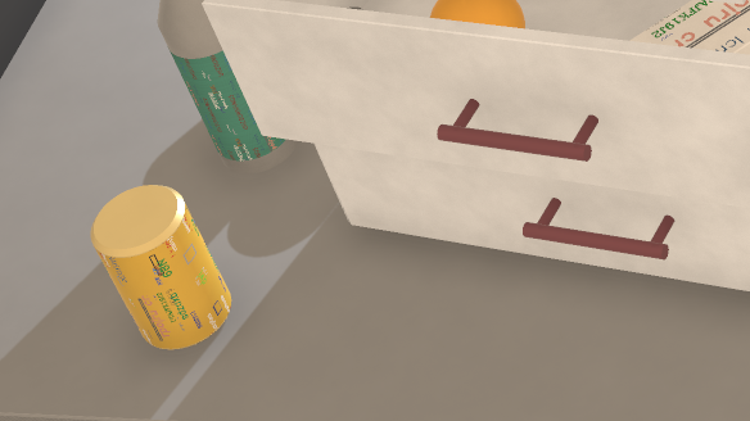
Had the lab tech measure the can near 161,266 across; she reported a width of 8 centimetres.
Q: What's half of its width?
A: That would be 4 centimetres.
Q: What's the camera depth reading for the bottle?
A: 213 centimetres.
